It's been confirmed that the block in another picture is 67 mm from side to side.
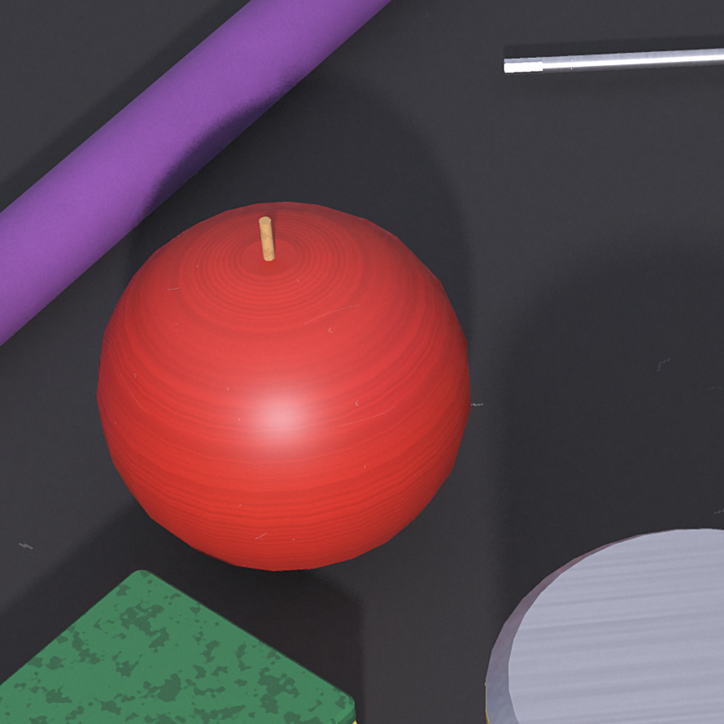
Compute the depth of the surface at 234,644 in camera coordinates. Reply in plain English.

628 mm from the camera.

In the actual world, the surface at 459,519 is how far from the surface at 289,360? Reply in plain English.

Just about 79 mm.

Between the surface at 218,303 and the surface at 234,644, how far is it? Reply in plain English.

Estimated: 72 mm.

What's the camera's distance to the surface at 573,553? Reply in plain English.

I'd say 687 mm.

